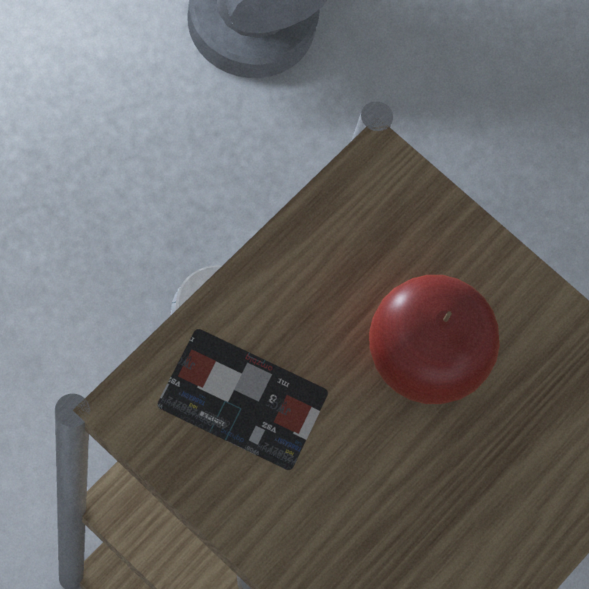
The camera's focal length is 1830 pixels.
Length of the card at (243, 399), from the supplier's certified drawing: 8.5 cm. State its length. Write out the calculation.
Real size = 8.5 cm (from the question)
There's nothing to calculate: the length is 8.5 cm.
